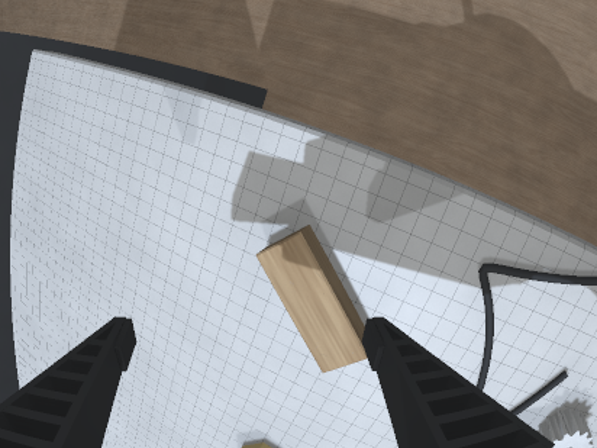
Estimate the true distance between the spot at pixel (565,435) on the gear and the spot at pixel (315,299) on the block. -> ~15.4 cm
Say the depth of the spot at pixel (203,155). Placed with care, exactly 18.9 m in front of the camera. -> I think there's been a mix-up: it looks like 18.9 cm, not 18.9 m.
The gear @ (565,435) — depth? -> ~14 cm
